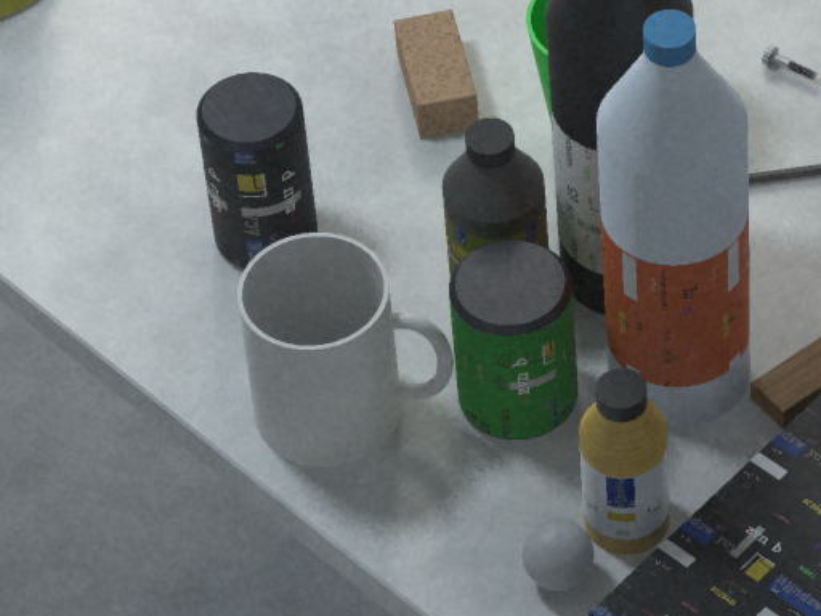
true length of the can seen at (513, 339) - 0.12 m
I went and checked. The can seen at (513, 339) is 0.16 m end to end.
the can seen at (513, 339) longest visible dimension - 0.16 m
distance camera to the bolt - 3.67 m
